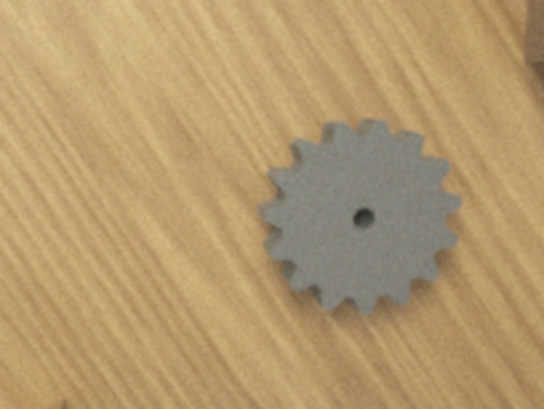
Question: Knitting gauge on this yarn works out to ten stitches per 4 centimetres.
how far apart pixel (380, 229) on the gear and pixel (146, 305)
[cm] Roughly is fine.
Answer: approx 6 centimetres

